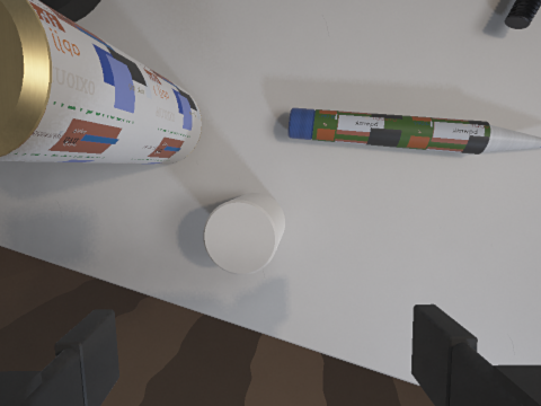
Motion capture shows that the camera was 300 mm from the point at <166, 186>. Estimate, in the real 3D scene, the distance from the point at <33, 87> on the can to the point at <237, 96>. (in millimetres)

186 mm

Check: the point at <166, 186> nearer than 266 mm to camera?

no

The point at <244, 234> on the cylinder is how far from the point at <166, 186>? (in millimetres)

117 mm

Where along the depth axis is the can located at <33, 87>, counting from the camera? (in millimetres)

114 mm

